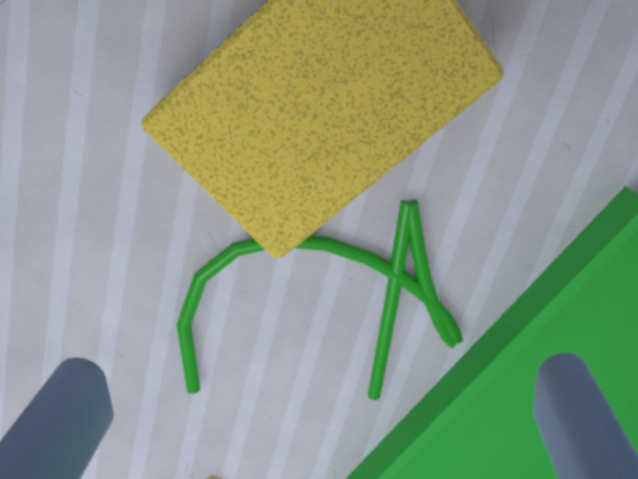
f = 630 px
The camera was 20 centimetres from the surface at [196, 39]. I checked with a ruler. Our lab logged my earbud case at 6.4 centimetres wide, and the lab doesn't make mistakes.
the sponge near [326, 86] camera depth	17.8 centimetres
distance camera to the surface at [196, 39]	20 centimetres
